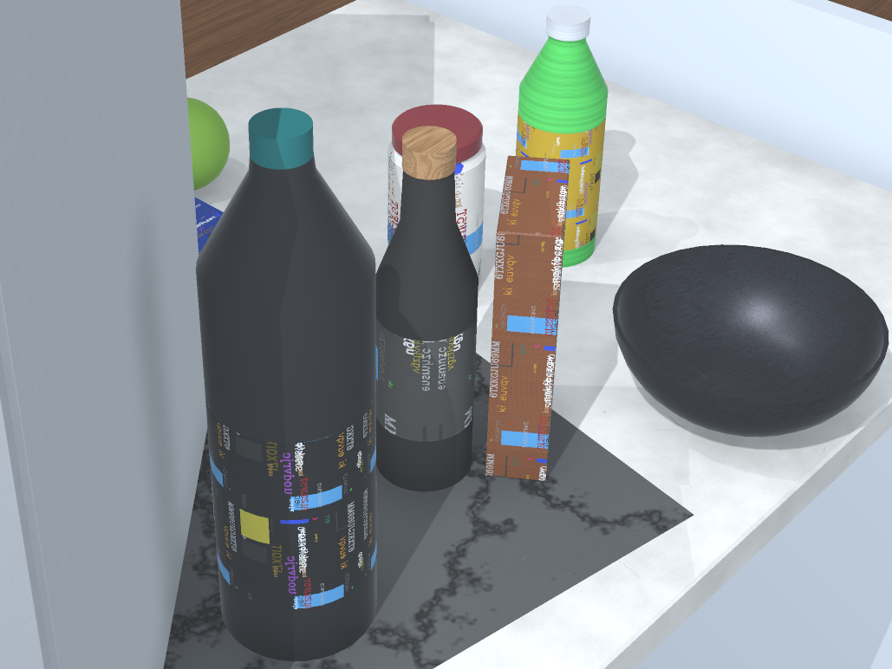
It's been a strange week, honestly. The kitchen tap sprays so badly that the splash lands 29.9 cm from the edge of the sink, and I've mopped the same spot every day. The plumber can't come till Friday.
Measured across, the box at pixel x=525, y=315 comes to 3.8 cm.
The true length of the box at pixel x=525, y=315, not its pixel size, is 19.7 cm.
